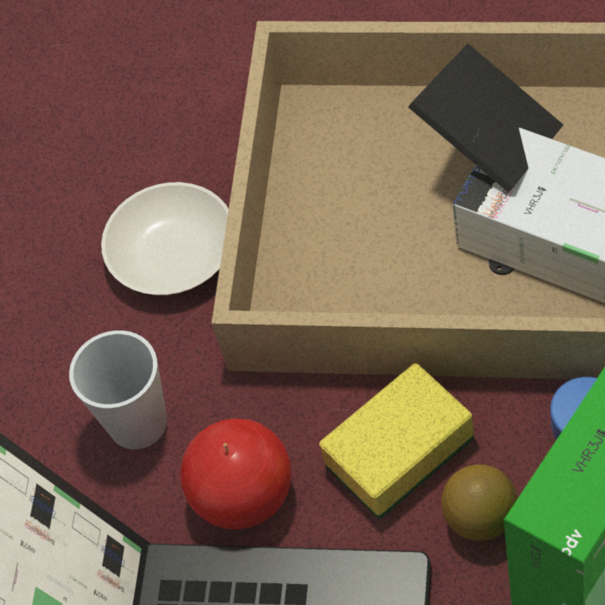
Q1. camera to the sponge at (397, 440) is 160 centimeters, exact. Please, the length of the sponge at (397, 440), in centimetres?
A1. 13 centimeters.

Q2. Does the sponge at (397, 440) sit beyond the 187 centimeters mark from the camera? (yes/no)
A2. No.

